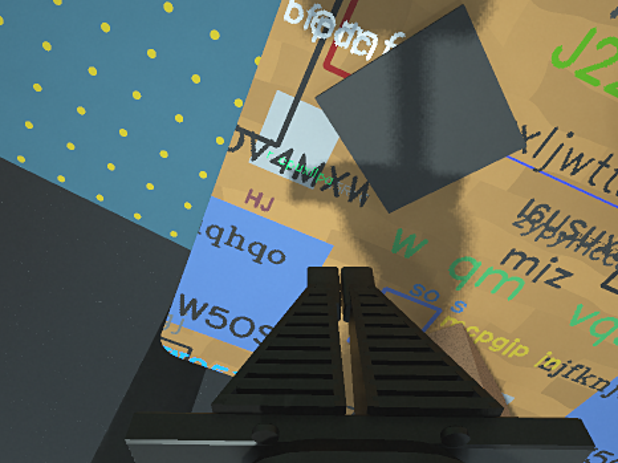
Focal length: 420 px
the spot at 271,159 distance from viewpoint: 22.6 centimetres
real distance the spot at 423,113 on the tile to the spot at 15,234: 122.2 centimetres
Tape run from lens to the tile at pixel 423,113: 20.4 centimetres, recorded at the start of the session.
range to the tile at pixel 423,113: 20.4 centimetres
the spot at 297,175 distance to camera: 23.1 centimetres
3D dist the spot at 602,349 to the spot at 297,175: 23.1 centimetres
